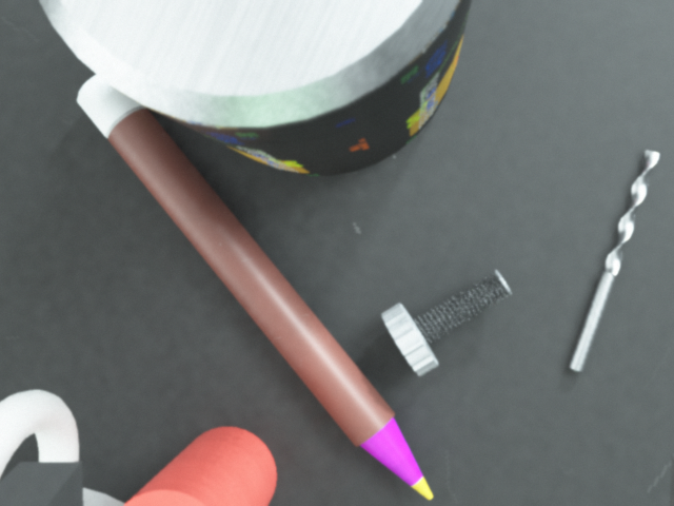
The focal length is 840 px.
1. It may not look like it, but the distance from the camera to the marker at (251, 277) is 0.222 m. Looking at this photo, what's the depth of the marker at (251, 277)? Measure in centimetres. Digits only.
22.2
